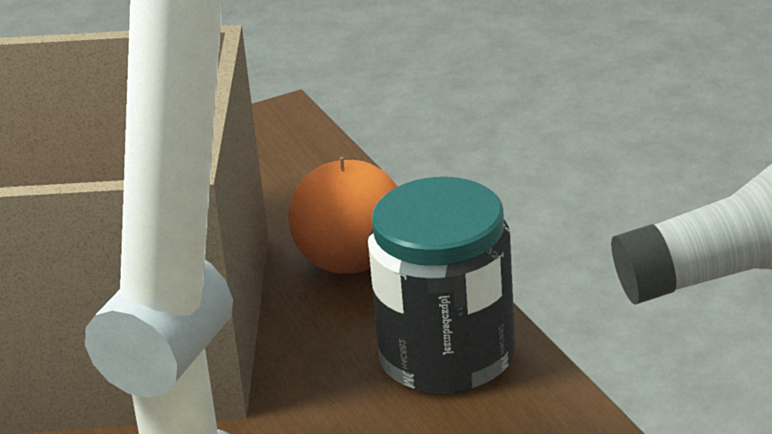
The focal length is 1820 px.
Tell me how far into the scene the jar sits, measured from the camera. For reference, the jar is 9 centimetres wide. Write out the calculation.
Actual span ≈ 9.0 cm (given)
Endpoints: (372, 289), (512, 281)
Apparent span = sqrt((512 - 372)^2 + (289 - 281)^2) = 140 px
Distance = focal length * actual span / apparent span = 1820 * 9.0 / 140 = 117.0 cm
